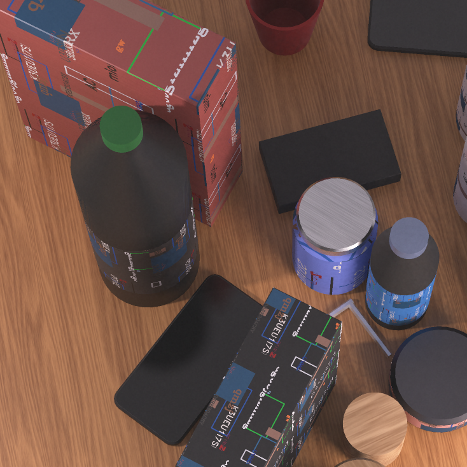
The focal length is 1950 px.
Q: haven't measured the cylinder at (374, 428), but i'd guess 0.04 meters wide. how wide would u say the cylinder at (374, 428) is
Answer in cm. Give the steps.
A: Distance from the camera ≈ 158.8 cm
Opposite edges: (343, 421), (405, 434)
Apparent size = √((405 − 343)² + (434 − 421)²) = 63 px
True size = distance from the camera × apparent size / focal length = 158.8 × 63 / 1950 = 5.1 cm
